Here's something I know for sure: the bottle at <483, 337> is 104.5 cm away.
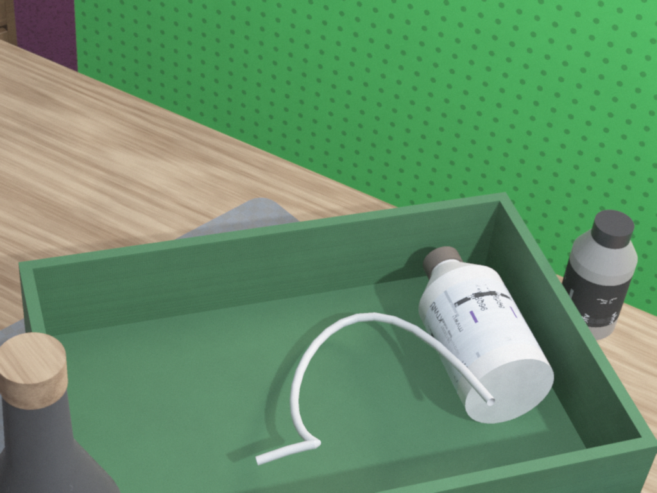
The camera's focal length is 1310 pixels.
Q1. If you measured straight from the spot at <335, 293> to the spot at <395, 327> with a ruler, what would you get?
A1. About 6.4 cm.

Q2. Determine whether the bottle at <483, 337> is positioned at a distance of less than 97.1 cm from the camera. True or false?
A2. False.

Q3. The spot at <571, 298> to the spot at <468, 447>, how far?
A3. About 17.5 cm.

